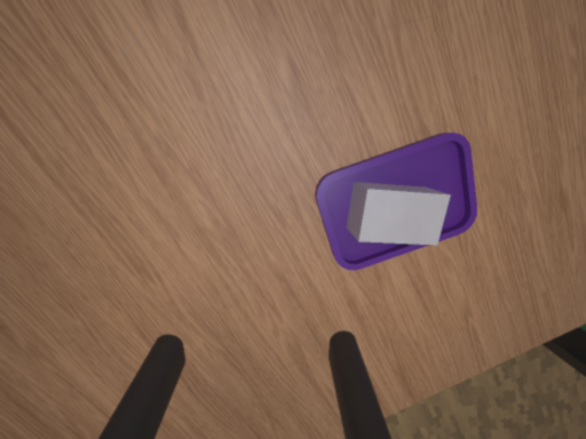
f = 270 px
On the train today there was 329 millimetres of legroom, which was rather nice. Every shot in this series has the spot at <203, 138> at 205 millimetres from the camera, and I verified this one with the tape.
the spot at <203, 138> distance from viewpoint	205 millimetres
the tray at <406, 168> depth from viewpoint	226 millimetres
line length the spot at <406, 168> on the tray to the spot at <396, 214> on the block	49 millimetres
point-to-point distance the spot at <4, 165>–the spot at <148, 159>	101 millimetres
